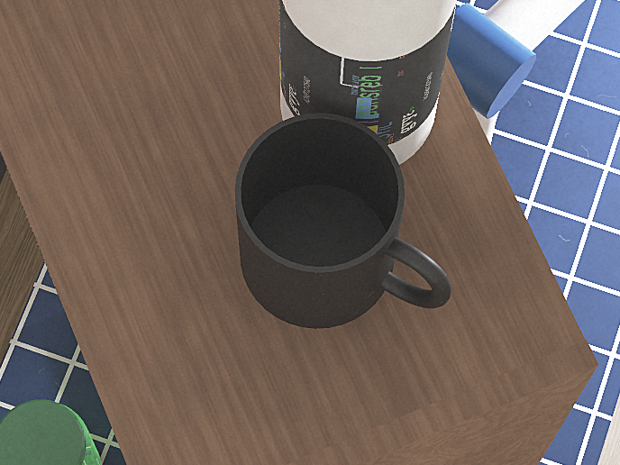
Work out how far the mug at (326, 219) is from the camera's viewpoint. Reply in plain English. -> The mug at (326, 219) sits about 103.7 cm away.
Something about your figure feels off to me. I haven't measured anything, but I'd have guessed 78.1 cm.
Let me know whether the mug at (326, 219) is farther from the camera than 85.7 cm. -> Yep
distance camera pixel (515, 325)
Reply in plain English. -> The depth is 102.3 cm.
